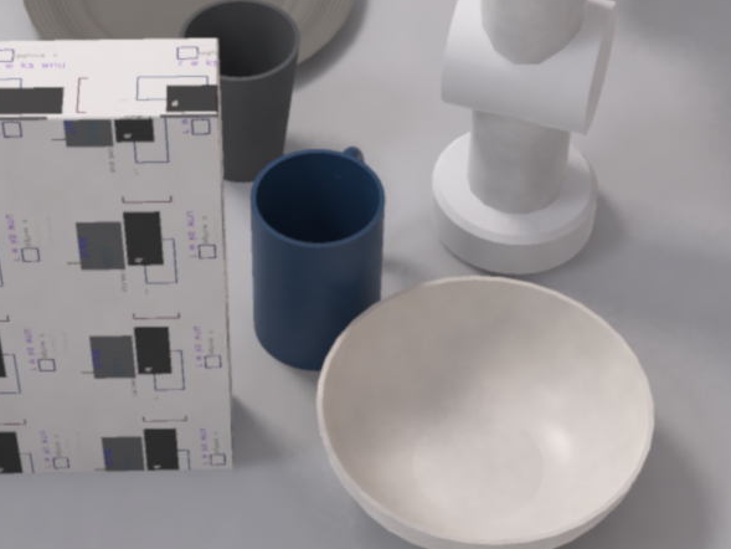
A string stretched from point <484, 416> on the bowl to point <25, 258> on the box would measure 0.31m.
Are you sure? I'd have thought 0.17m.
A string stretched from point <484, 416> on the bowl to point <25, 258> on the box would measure 0.31m.
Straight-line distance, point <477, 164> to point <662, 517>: 0.24m.
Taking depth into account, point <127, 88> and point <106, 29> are 0.44m apart.
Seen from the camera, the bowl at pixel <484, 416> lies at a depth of 1.22m.
